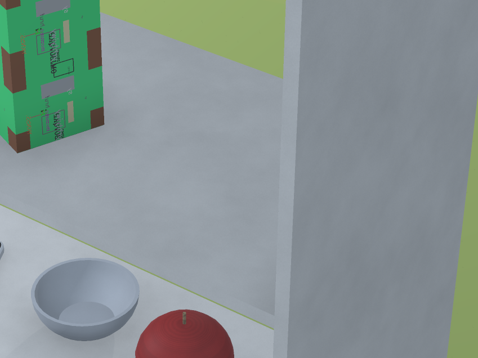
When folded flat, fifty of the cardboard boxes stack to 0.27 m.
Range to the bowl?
1.33 m.
